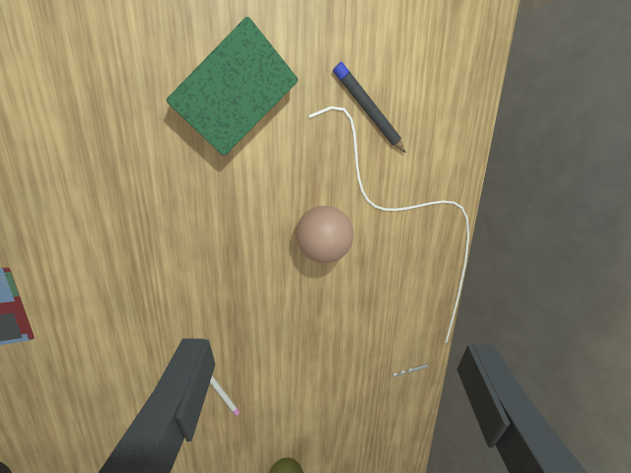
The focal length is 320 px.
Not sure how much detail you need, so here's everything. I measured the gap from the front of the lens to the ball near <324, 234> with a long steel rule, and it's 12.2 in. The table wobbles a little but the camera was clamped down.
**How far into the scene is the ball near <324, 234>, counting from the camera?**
Depth: 12.2 in.

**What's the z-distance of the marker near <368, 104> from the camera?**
Depth: 12.9 in.

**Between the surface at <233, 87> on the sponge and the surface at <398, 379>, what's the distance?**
Straight line: 18.3 in.

